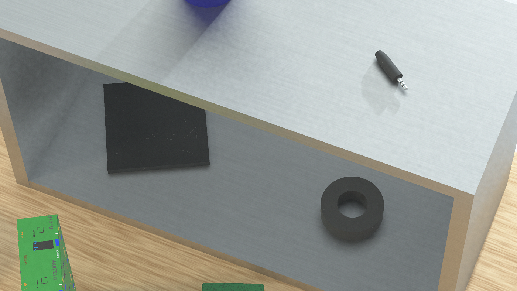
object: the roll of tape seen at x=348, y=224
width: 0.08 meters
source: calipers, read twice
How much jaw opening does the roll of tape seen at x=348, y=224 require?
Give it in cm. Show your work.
Actual size ≈ 8.0 cm (as stated)
So the width is 8.0 cm.
